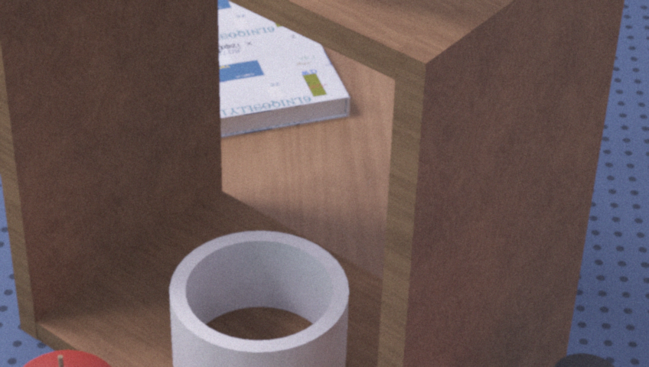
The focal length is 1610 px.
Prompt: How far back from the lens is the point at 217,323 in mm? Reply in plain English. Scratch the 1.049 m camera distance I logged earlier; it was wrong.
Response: It's about 874mm away.

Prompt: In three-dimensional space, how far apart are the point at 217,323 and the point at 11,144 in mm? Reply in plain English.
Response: Approximately 157mm.

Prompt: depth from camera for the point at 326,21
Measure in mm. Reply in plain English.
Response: 605mm.

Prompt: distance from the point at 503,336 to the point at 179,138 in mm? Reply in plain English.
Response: About 245mm apart.

